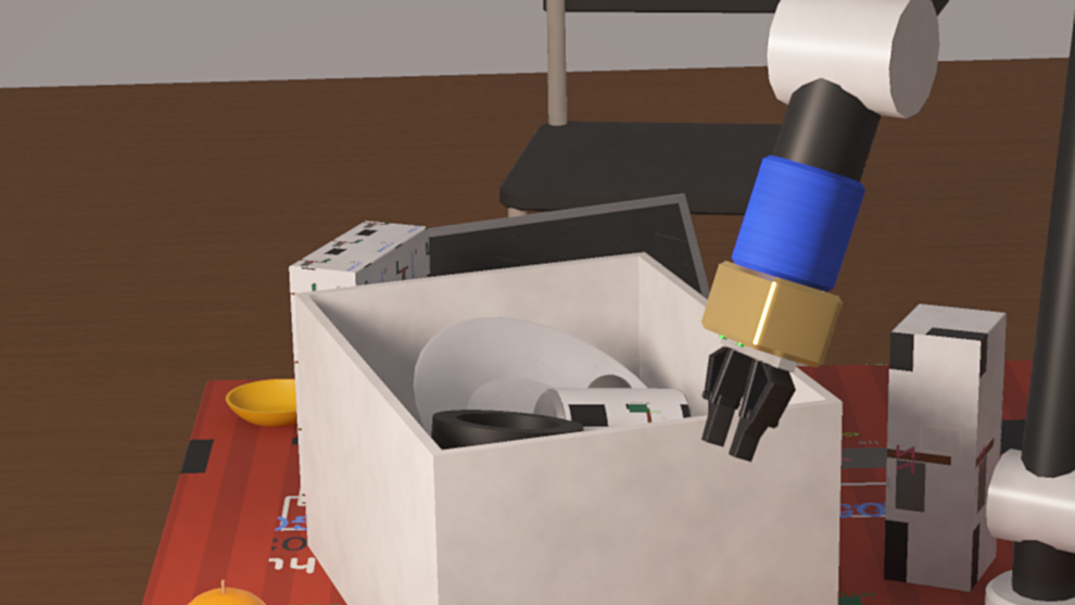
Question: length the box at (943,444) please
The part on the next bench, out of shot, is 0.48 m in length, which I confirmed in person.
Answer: 0.22 m.

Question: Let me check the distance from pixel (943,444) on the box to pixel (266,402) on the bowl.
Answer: 0.74 m.

